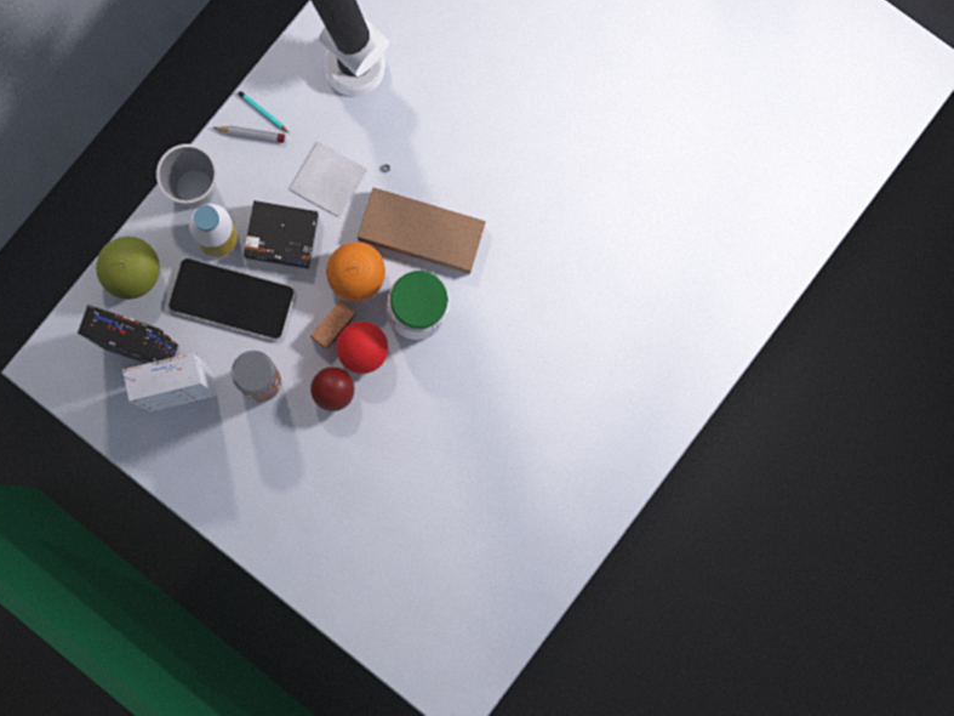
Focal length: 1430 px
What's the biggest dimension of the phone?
That's around 0.15 m.

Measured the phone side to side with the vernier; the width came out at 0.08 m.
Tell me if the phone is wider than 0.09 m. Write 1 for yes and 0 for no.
0

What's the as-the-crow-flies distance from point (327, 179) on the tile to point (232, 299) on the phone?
0.21 m

